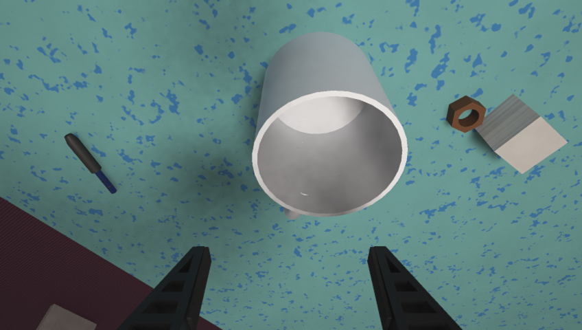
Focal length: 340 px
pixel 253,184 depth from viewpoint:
34.9 cm.
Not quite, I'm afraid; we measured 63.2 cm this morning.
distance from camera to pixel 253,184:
63.2 cm.
